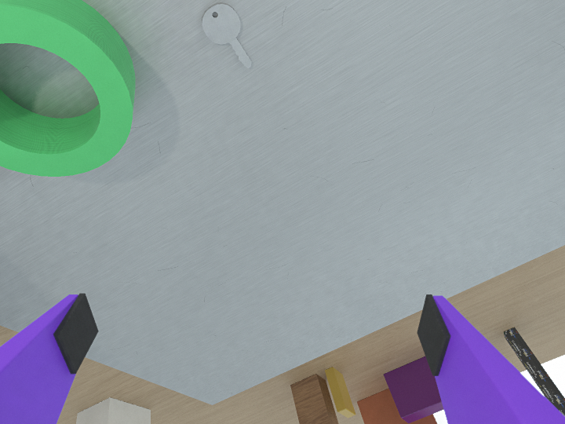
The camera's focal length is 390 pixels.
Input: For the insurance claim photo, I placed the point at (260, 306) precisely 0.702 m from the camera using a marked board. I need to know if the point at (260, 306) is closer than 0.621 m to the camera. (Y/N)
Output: N
